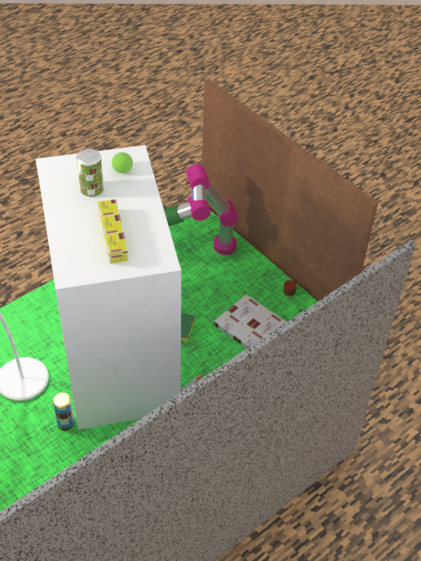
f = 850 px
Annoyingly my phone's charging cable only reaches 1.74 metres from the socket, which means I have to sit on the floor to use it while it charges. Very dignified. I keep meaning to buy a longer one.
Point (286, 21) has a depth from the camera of 5.36 metres.
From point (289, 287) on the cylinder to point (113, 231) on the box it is 0.94 metres.
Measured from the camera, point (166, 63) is 5.01 metres away.
